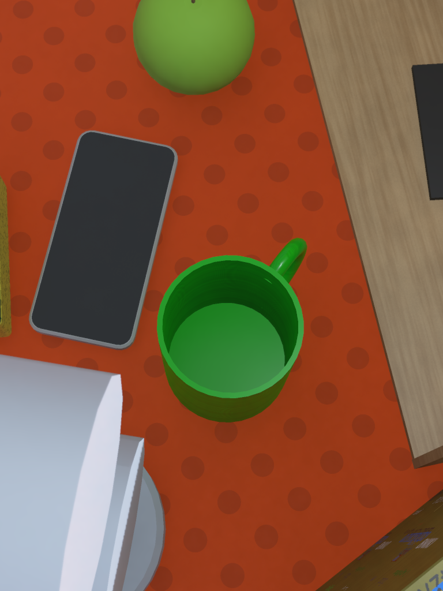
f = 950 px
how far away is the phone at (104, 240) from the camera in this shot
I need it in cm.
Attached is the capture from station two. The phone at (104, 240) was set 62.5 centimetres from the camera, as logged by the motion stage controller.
62.5 centimetres.
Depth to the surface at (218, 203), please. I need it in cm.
Approximately 64.2 centimetres.
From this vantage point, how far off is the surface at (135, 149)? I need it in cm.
Approximately 64.2 centimetres.
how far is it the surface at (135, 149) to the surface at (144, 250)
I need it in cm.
Approximately 7.2 centimetres.
